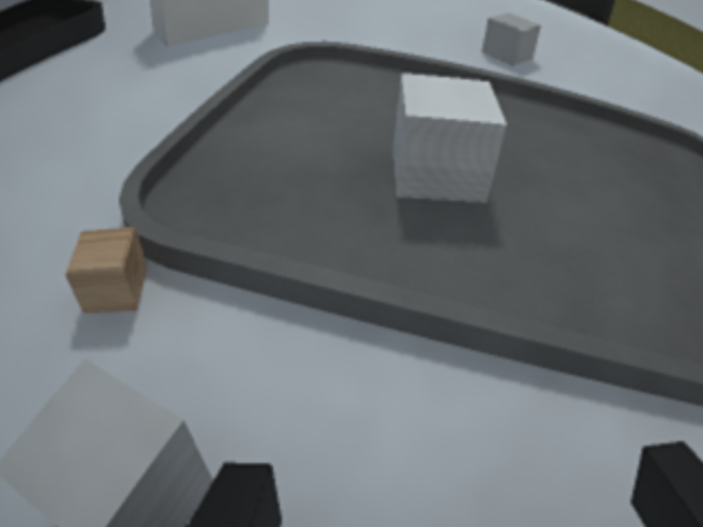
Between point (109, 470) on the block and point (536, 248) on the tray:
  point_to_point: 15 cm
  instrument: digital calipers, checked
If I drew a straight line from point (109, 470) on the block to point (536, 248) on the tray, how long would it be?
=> 15 cm
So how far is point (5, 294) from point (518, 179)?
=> around 19.9 cm
